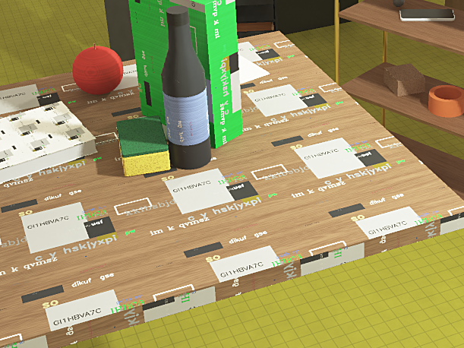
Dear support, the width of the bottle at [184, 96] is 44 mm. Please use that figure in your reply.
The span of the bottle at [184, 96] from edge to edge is 44 mm.
